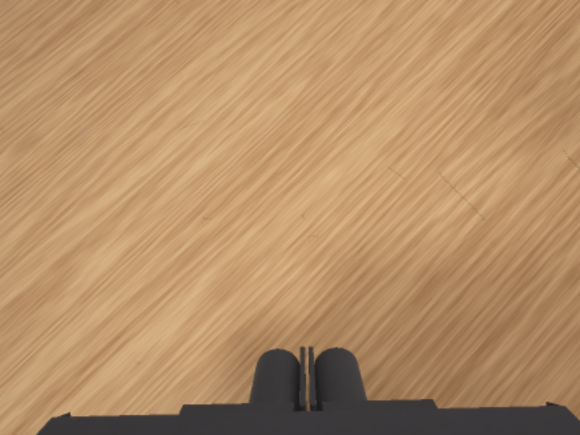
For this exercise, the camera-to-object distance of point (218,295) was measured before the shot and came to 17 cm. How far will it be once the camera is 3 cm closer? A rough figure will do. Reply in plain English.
It works out to 14 cm.
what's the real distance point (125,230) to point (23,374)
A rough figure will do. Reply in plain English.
The segment joining point (125,230) and point (23,374) has a length of 7 cm.
